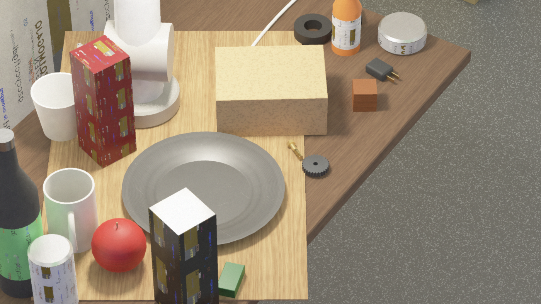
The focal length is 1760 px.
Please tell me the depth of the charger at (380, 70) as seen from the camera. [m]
3.01 meters
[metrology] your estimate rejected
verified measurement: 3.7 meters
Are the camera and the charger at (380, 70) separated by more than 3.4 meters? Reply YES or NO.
YES
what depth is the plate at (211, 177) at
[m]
3.49 meters
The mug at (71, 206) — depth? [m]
3.26 meters
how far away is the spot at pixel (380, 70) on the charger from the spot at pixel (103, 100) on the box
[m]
0.63 meters
